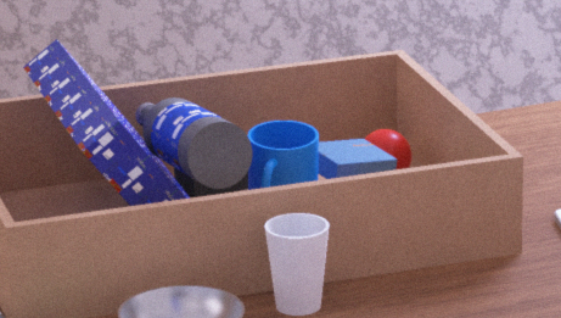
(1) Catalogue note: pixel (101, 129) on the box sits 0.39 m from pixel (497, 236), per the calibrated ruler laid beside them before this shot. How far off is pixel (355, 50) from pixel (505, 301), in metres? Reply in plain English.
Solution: Straight line: 2.24m.
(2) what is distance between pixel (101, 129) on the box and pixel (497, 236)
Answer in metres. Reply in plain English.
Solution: Straight line: 0.39m.
